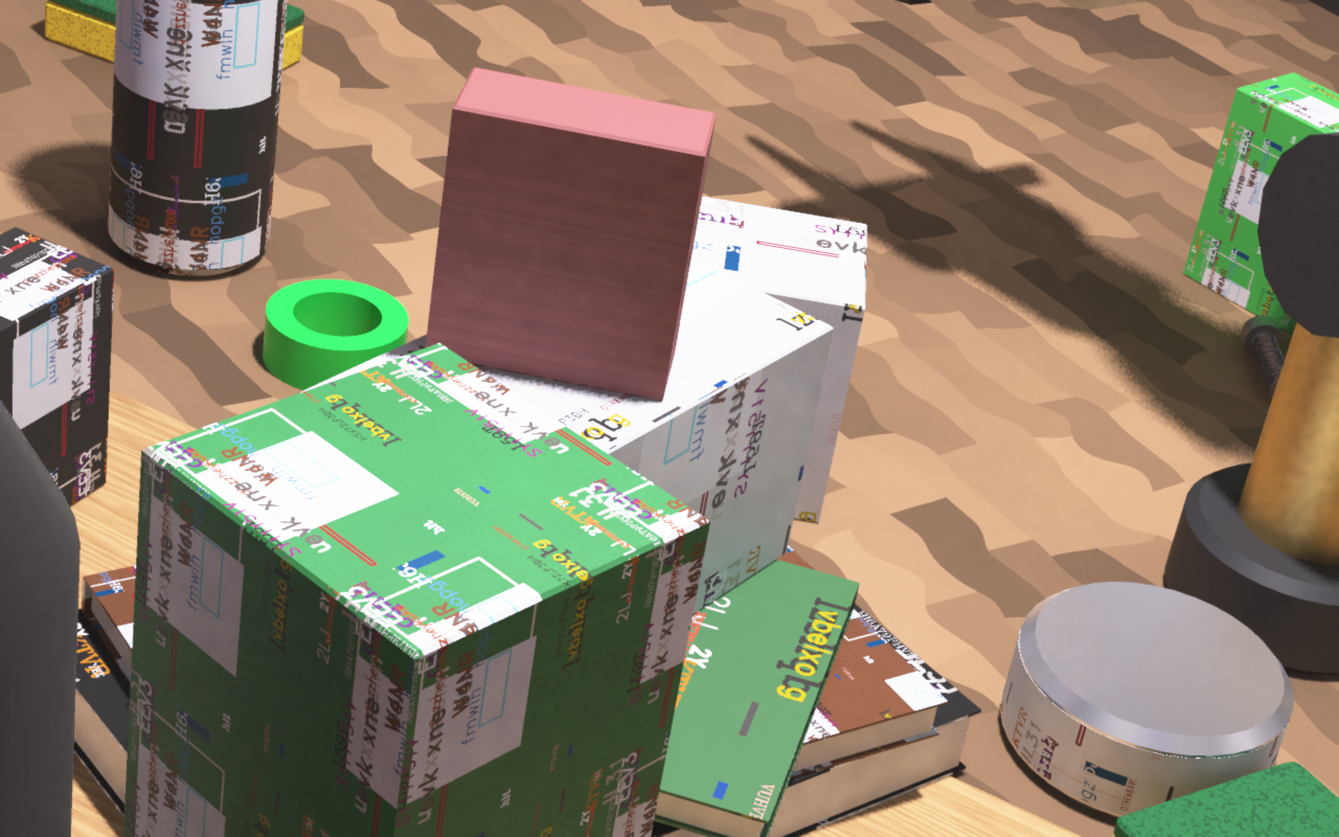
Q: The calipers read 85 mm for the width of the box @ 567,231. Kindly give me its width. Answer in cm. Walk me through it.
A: Real size = 8.5 cm (as stated)
Answer: 8.5 cm
